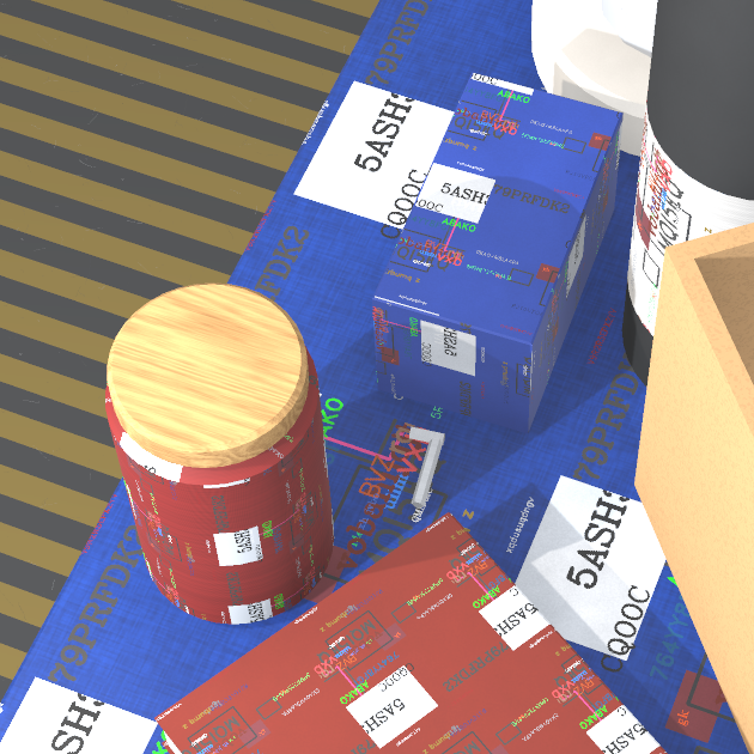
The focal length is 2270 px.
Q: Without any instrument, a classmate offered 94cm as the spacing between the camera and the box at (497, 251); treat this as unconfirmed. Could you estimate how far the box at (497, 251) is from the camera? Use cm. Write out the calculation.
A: Real size ≈ 13.9 cm
Edges: (435, 404), (554, 95)
Size in the image = √((554 − 435)² + (404 − 95)²) = 331 px
Distance from the camera = focal length × real size ÷ size in the image = 2270 × 13.9 ÷ 331 = 95.3 cm
